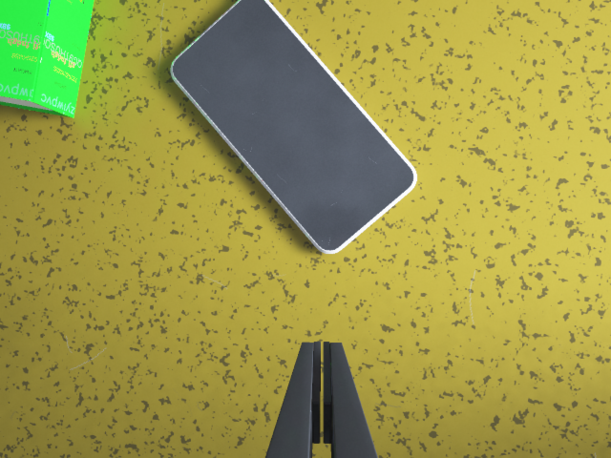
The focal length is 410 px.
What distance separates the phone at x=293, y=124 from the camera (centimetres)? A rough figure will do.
roughly 24cm
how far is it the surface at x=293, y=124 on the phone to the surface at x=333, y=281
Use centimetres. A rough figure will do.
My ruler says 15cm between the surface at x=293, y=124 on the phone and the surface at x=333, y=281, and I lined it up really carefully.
15cm
